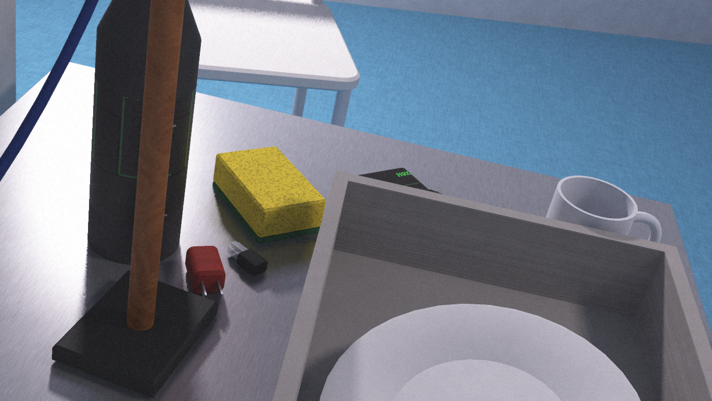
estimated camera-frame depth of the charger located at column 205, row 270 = 28.3 inches
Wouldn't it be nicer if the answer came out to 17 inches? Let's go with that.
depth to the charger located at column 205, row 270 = 28.3 inches
